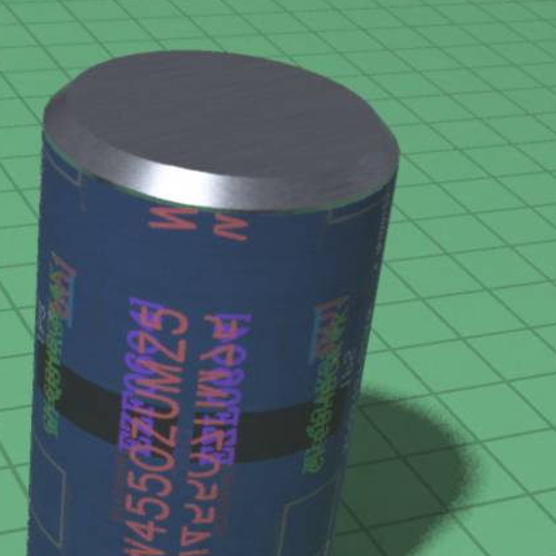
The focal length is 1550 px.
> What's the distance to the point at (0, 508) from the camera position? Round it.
37 cm.
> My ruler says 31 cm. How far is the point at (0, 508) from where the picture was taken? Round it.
31 cm.
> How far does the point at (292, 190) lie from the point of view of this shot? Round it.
22 cm.
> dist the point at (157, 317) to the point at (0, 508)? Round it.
10 cm.
